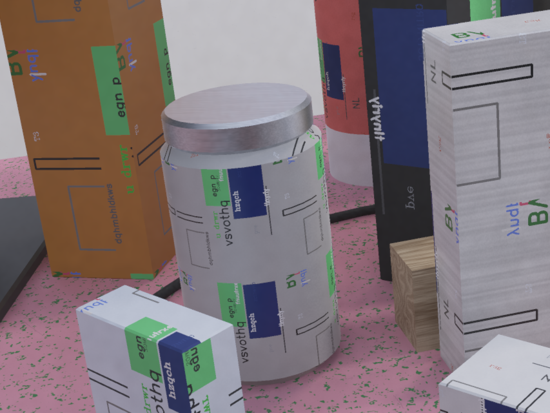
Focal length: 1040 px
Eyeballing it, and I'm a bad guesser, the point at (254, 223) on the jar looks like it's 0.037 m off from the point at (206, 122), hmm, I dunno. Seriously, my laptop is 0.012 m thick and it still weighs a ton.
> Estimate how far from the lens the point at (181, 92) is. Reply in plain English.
The z-distance from the camera to the point at (181, 92) is 3.335 m.
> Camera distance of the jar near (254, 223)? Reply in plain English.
The camera is separated from the jar near (254, 223) by 0.484 m.
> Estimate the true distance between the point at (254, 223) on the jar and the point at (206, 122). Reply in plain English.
The direct distance between the point at (254, 223) on the jar and the point at (206, 122) works out to 0.052 m.
